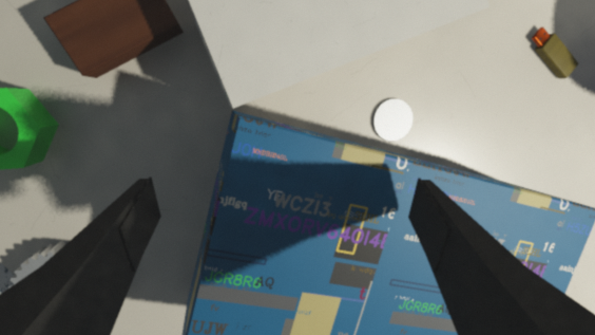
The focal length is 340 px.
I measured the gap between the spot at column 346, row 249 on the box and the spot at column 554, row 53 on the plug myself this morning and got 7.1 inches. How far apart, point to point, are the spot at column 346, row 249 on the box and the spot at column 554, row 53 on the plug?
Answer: It comes to 7.1 inches.
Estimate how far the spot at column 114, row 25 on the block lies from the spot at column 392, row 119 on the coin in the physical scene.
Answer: 5.8 inches
